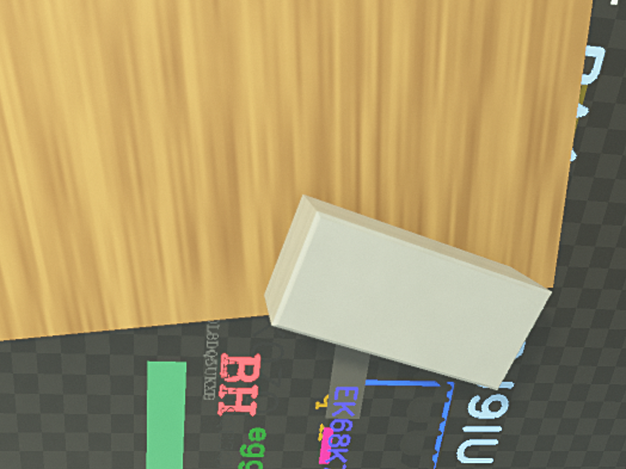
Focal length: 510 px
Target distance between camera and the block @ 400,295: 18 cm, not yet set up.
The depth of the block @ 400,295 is 16 cm.
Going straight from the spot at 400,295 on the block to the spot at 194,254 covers 7 cm.
